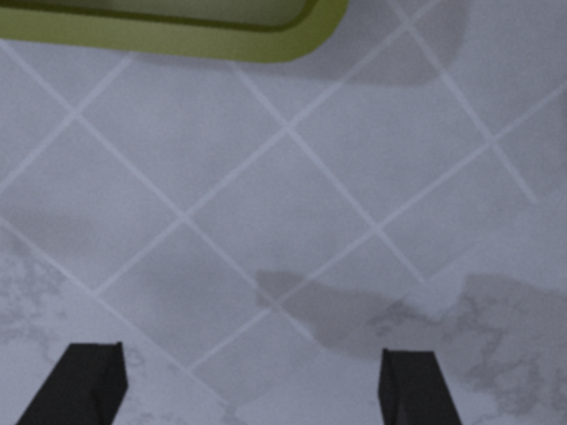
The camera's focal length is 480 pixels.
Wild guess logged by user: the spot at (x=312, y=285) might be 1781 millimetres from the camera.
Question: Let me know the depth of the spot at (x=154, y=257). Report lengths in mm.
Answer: 201 millimetres

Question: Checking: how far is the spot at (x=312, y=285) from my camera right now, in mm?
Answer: 207 millimetres

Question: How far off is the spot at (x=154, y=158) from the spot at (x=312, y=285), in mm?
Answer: 84 millimetres

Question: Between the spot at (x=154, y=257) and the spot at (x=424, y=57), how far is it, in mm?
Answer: 132 millimetres

